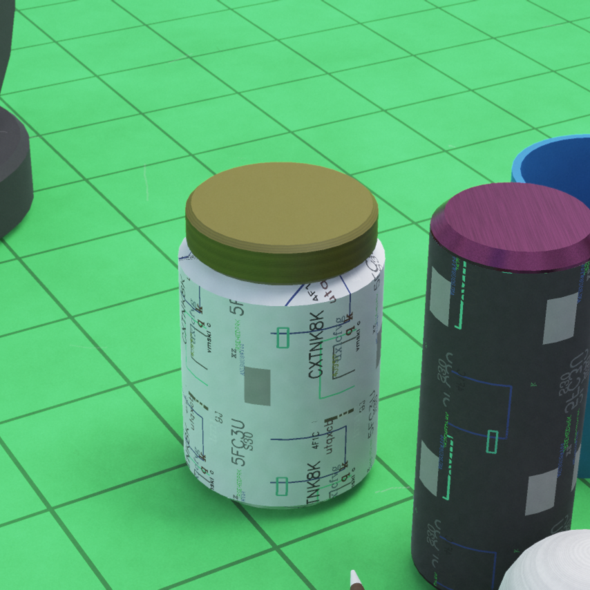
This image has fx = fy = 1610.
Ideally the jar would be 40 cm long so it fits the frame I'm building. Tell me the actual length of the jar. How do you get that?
Depth ≈ 56.5 cm
Edge pixels: (281, 162), (281, 508)
Size in pixels = 508 - 162 = 346 px
Real size = depth · size in pixels / focal length = 56.5 · 346 / 1610 = 12.1 cm
